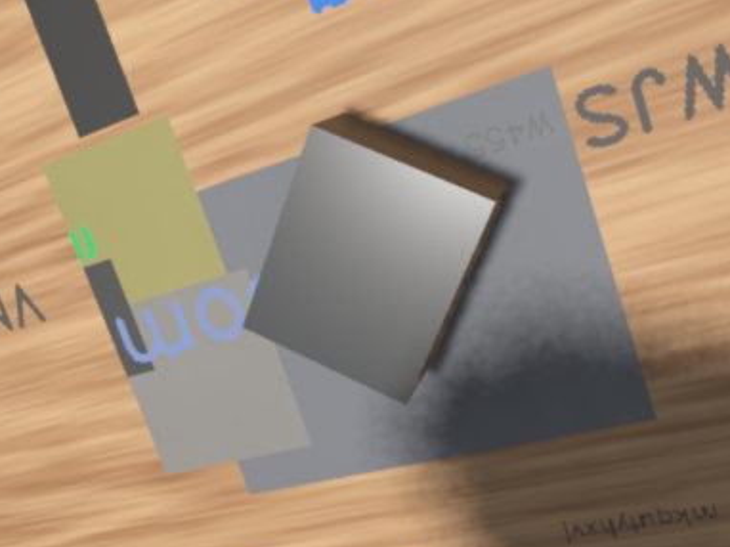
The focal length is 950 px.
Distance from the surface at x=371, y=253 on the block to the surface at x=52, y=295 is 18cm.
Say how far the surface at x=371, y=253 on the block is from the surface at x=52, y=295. 18cm
